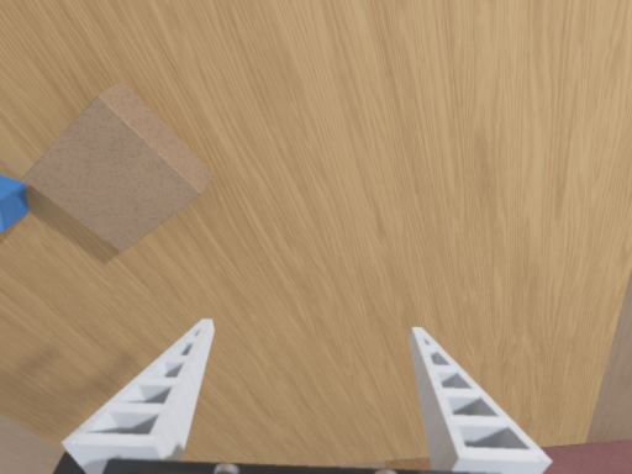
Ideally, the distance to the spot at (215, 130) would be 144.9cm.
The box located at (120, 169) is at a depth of 25.9cm.
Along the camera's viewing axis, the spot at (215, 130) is 27.4cm out.
